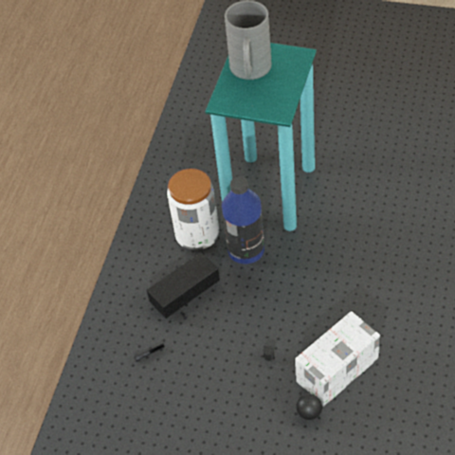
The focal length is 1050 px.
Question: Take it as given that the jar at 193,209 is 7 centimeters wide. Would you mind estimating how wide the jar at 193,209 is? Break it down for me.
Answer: Real size: about 7.0 cm (your figure)
No estimate is needed, so the answer is 7.0 cm.
